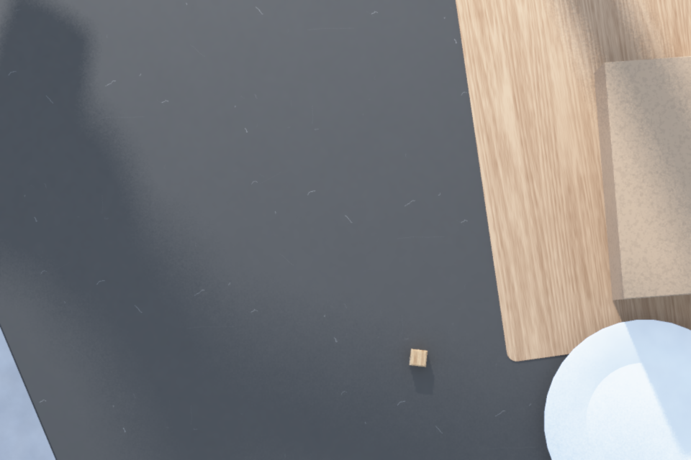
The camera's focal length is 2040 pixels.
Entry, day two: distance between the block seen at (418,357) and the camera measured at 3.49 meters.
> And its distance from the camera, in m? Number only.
3.49
